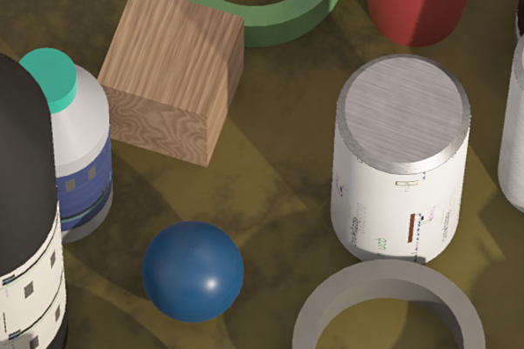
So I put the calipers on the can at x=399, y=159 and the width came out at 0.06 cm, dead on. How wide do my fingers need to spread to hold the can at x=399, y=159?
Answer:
It looks closer to 0.06 m, so I'd double-check that 0.06 cm.
